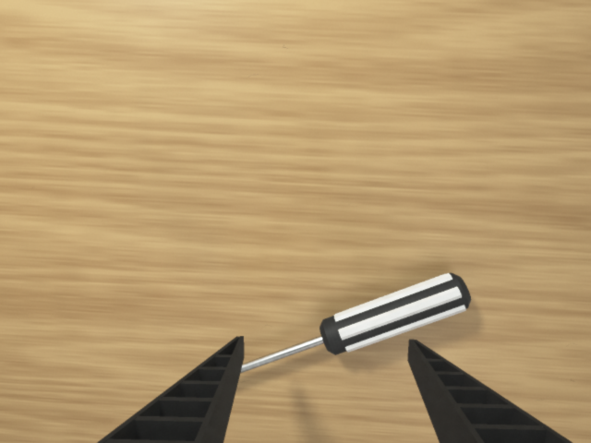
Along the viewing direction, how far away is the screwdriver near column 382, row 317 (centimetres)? 19.6 centimetres or so.
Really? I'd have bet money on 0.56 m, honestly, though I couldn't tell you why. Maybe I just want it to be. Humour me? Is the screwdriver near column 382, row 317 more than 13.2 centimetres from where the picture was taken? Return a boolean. True
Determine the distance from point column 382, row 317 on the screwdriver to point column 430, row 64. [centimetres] Approximately 12.9 centimetres.
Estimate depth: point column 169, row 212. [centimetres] Roughly 21 centimetres from the viewpoint.
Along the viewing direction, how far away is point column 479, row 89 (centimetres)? 19.1 centimetres.
